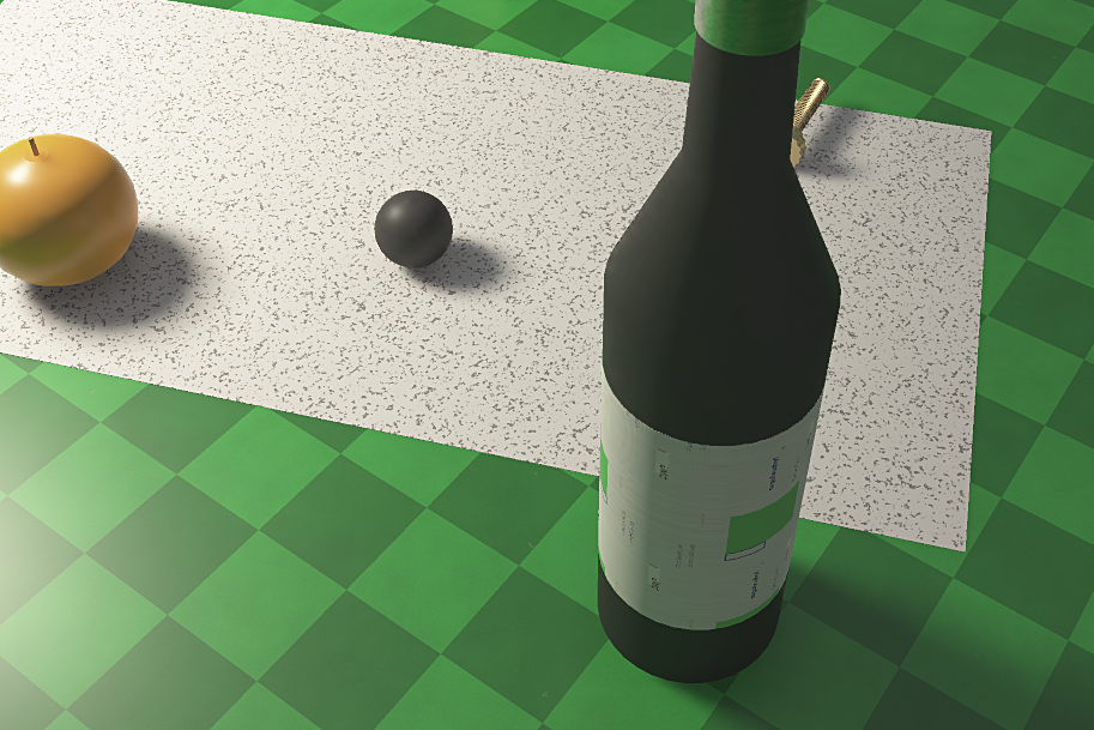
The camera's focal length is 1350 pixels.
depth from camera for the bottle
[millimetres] 401 mm
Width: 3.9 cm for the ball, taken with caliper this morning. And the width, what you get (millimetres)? 39 mm
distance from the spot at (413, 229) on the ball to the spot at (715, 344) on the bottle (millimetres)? 303 mm
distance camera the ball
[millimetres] 673 mm
